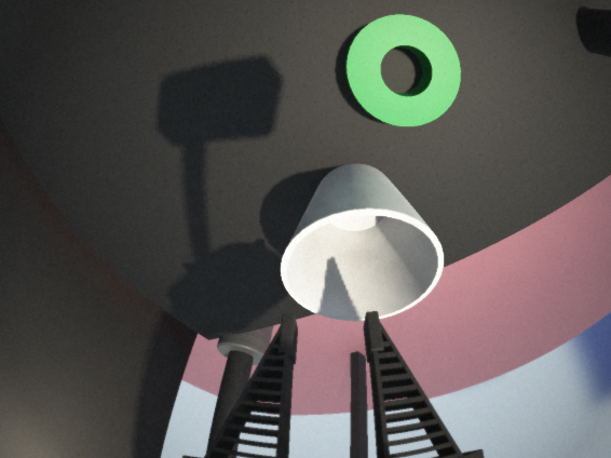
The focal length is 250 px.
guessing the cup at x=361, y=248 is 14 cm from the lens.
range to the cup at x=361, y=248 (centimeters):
19.2
